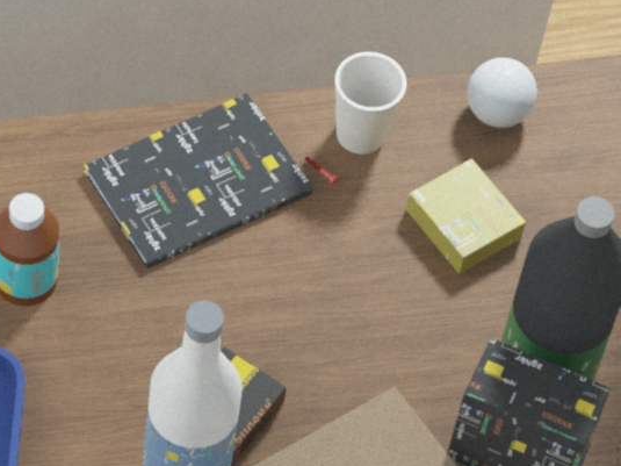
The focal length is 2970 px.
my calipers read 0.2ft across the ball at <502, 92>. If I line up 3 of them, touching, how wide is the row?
It works out to 0.6ft.
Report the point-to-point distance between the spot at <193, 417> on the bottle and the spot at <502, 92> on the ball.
I get 1.7ft.
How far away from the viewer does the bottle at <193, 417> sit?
It's 7.7ft away.
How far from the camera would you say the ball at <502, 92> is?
That's 8.7ft.
